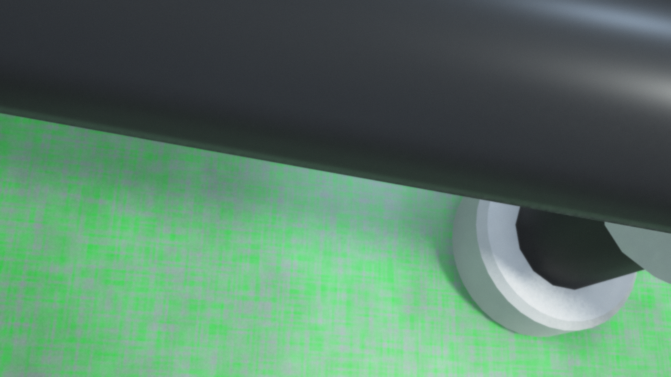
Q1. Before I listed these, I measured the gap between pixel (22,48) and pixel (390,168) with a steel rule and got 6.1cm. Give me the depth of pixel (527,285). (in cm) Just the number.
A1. 30.1

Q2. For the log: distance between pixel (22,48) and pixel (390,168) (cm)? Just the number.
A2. 6.1

